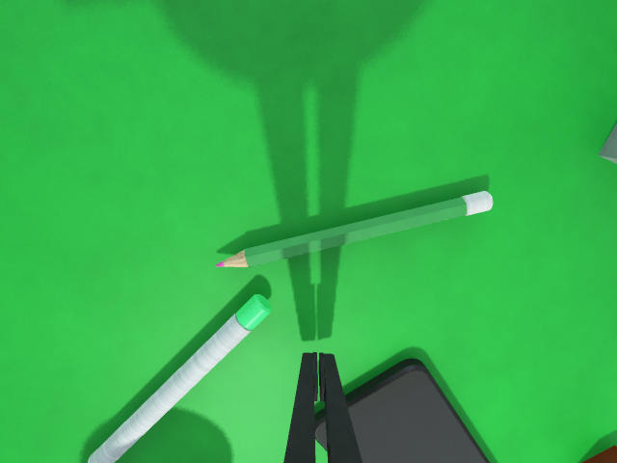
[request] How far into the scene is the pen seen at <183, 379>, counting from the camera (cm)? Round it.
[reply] 17
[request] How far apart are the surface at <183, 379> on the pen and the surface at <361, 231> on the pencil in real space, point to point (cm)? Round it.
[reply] 10
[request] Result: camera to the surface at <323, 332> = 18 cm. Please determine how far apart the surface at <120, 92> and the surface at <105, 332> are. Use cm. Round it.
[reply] 10
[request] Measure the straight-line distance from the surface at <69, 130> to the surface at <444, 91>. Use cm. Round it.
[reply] 14
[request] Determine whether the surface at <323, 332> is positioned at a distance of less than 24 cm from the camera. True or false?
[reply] true
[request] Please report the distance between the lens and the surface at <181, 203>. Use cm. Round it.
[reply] 15
